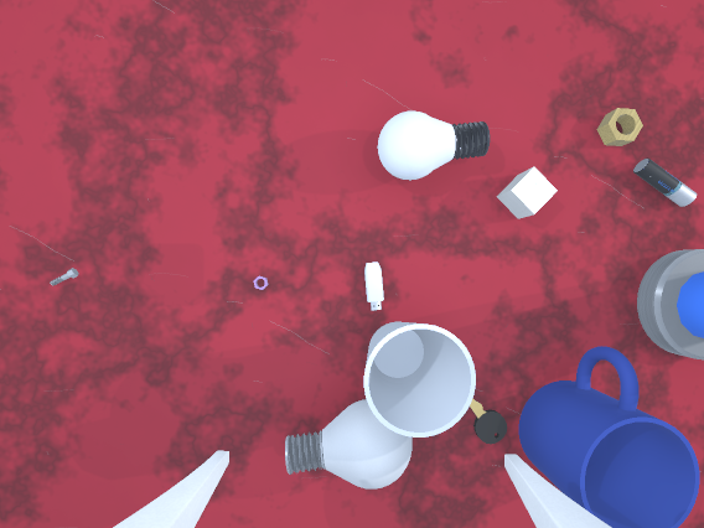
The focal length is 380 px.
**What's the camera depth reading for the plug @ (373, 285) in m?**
0.296 meters

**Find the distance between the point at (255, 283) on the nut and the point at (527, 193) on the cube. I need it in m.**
0.218 meters

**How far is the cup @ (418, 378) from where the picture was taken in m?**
0.287 meters

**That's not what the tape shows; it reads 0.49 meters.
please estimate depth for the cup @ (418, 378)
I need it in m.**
0.49 meters

